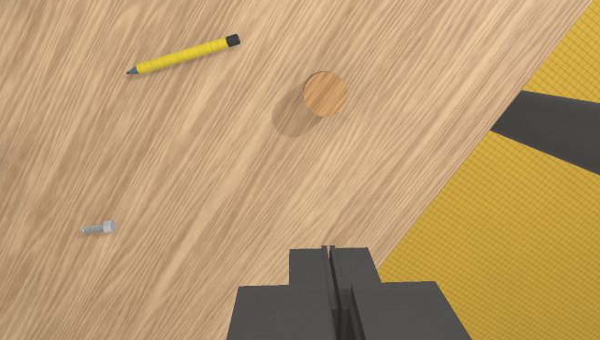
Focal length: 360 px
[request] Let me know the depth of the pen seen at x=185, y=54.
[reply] 13.9 in
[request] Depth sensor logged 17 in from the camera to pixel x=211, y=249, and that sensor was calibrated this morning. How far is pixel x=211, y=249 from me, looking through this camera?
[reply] 17 in
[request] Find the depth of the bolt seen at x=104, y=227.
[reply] 16.1 in
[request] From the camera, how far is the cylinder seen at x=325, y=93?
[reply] 13.7 in
